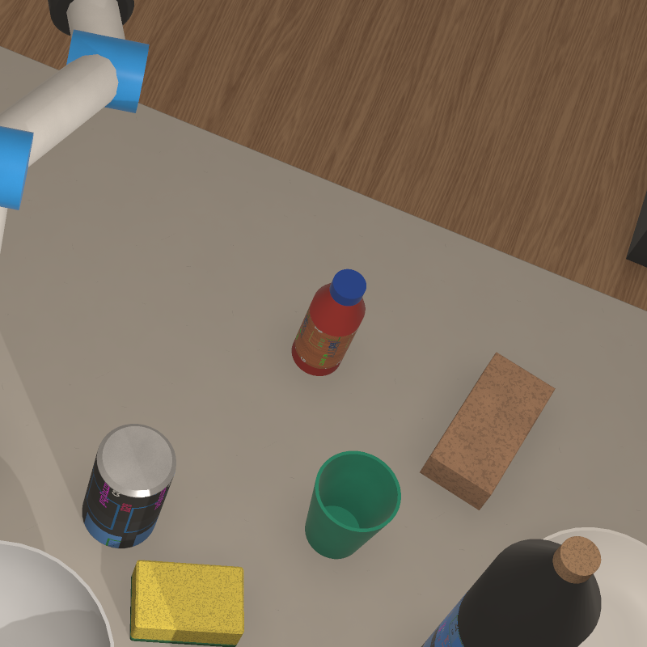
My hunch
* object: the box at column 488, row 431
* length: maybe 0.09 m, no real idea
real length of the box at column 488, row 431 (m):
0.14
